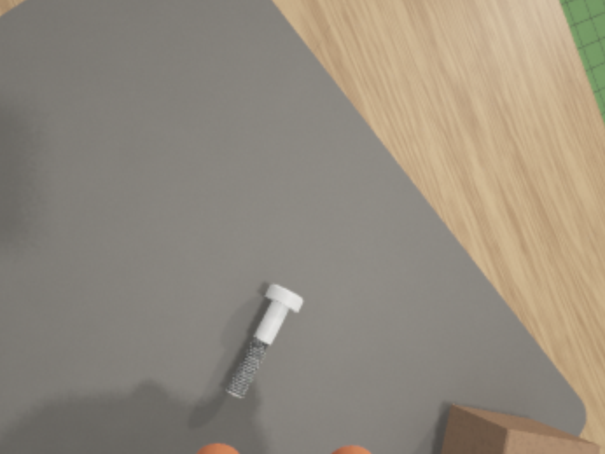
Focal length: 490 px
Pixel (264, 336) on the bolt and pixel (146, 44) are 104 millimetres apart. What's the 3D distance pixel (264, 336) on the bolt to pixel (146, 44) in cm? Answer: The stated value is 10.4 centimetres.
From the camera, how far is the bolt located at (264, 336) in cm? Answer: 15.9 centimetres from the camera.
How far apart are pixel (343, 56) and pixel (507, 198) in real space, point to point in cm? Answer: 8.8 centimetres
